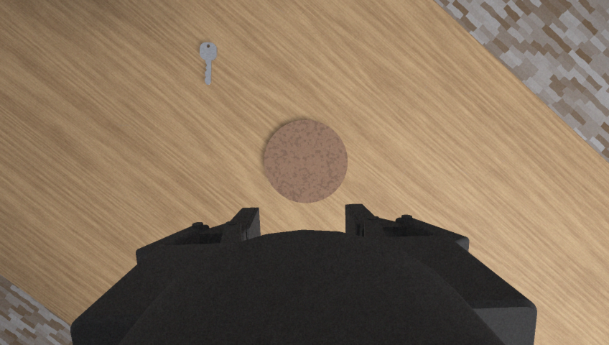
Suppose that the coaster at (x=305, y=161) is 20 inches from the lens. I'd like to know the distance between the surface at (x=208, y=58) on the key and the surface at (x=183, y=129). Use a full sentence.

Measured point to point, the surface at (x=208, y=58) on the key and the surface at (x=183, y=129) are 4.8 inches apart.

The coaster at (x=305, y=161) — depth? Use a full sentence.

Seen from the camera, the coaster at (x=305, y=161) lies at a depth of 20 inches.

